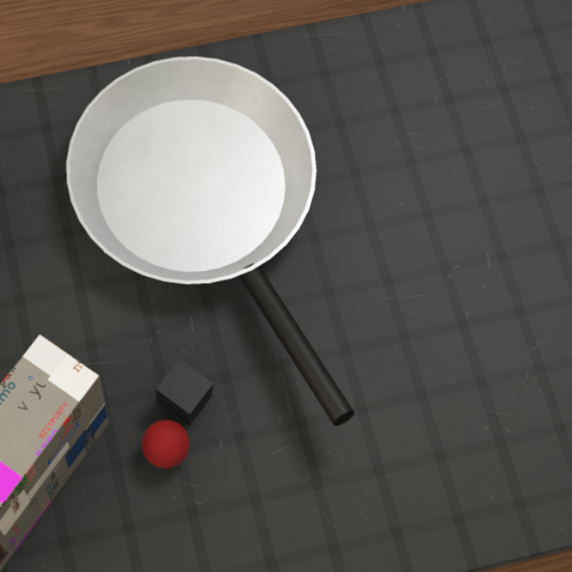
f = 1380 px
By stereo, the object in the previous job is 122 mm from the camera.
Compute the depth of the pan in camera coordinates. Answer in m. It's about 1.36 m away.
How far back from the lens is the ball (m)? Estimated at 1.22 m.
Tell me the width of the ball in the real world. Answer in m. It measures about 0.04 m.
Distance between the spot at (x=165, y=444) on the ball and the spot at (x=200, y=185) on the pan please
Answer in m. My estimate is 0.27 m.
